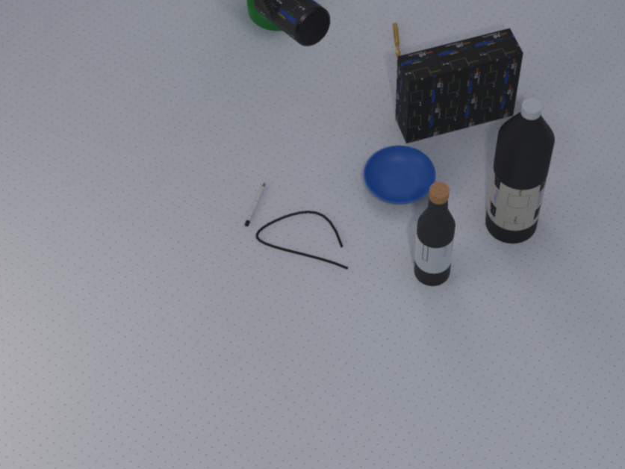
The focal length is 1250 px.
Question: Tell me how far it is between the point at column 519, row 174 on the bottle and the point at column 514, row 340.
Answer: about 0.27 m

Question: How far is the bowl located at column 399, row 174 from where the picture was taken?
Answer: about 2.18 m

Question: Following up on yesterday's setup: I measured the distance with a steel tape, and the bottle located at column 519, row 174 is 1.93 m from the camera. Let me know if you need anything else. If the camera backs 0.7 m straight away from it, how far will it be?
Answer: 2.63 m

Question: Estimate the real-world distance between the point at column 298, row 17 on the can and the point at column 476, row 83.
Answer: about 0.4 m

